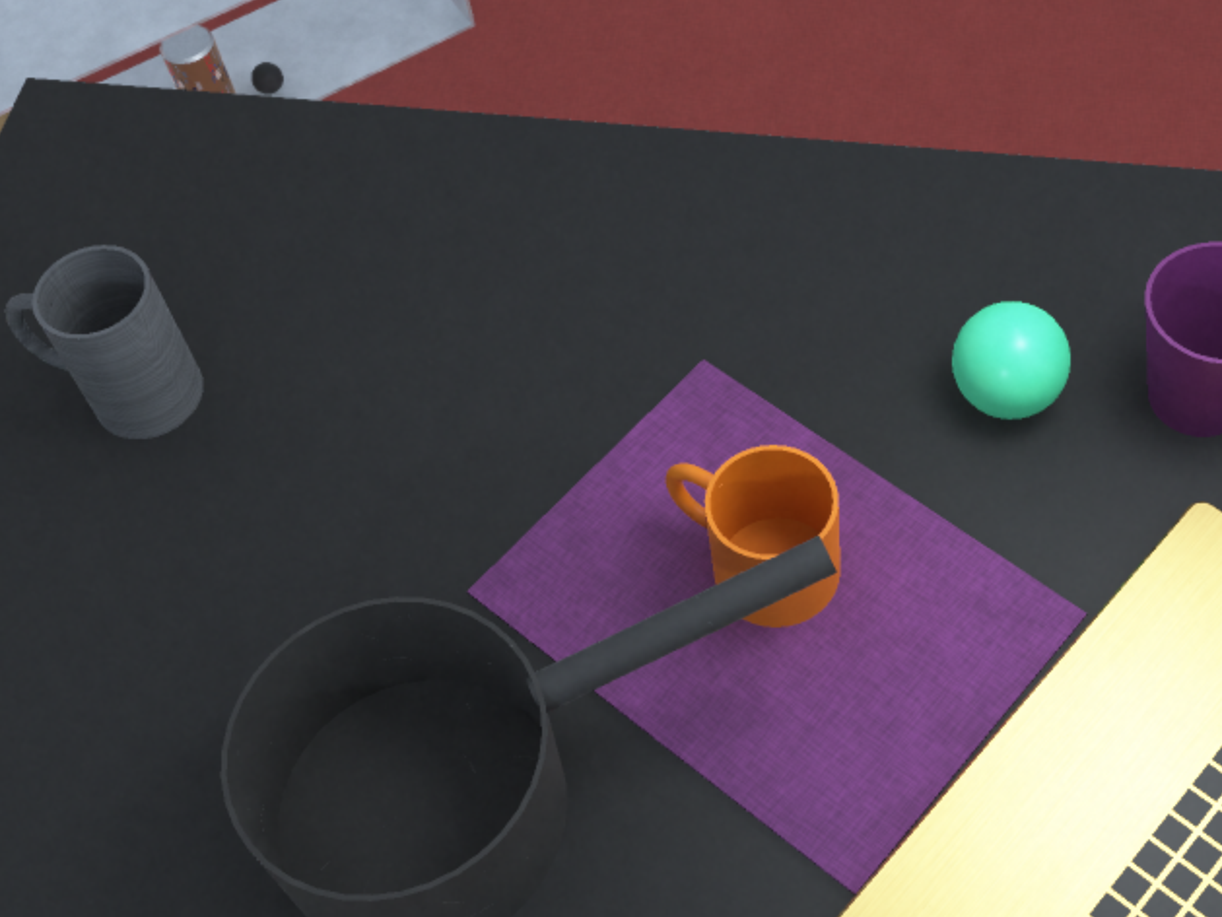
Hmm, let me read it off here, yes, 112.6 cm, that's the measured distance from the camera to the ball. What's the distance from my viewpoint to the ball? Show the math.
Distance = 112.6 cm (your figure)
So the depth is 112.6 cm.
